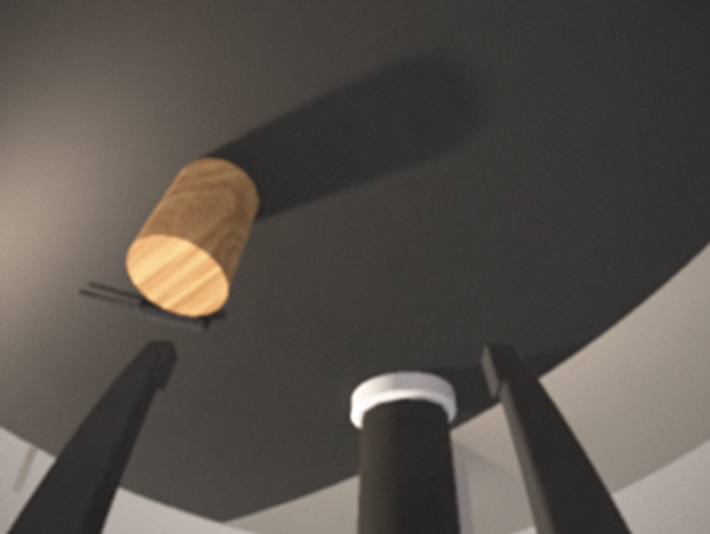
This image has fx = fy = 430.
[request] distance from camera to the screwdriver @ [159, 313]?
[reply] 294 millimetres.
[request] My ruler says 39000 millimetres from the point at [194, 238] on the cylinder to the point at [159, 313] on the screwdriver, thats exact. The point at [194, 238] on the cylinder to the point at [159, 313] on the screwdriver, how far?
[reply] About 150 millimetres, going by the photo. Is 39000 millimetres a typo?
